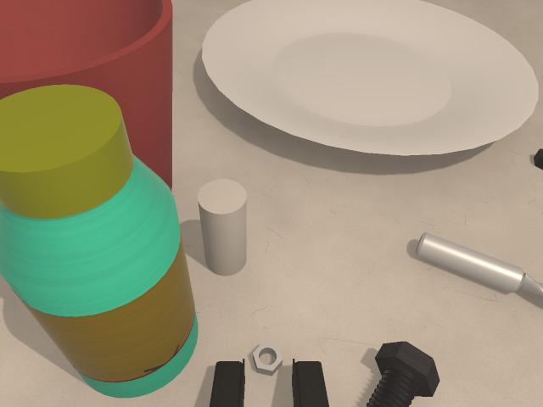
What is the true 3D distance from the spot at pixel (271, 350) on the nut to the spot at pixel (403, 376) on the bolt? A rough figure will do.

approx. 0.05 m

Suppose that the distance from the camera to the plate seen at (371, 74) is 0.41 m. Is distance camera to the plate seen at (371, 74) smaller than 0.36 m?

no

